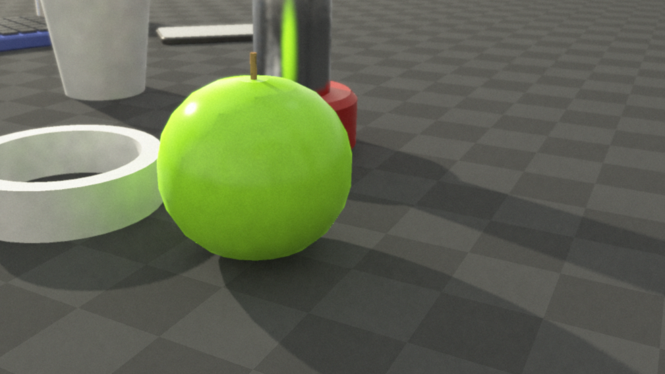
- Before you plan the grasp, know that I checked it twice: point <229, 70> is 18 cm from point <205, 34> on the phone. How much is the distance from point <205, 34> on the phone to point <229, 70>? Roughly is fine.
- 18 cm
